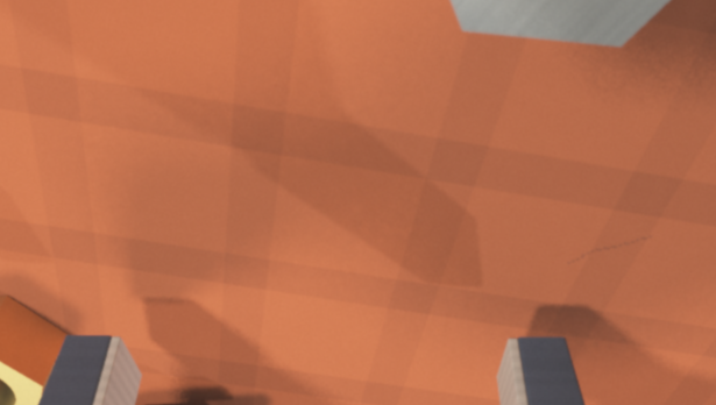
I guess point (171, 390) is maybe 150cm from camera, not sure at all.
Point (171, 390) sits 15cm from the camera.
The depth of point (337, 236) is 12cm.
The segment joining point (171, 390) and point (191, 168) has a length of 7cm.
